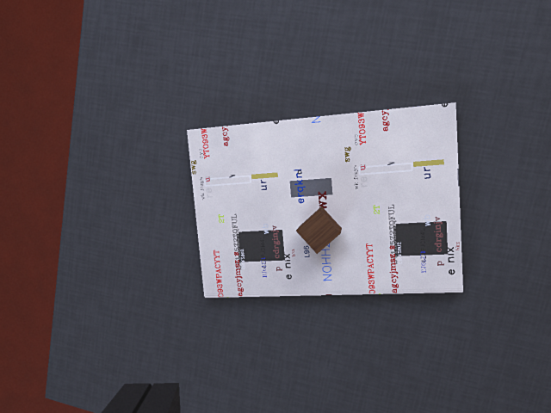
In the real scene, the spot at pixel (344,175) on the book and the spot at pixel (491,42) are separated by 13.8 centimetres, point to point.
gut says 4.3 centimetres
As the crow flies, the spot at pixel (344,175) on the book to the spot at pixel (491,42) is 13.8 centimetres.
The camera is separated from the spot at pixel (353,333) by 35.4 centimetres.
